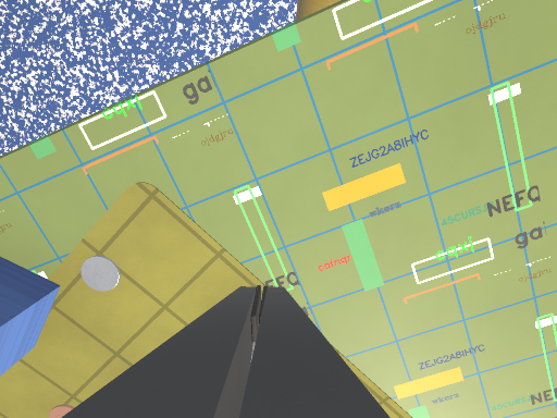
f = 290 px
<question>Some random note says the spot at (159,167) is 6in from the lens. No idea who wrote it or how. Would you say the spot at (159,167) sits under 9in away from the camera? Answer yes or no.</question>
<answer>yes</answer>
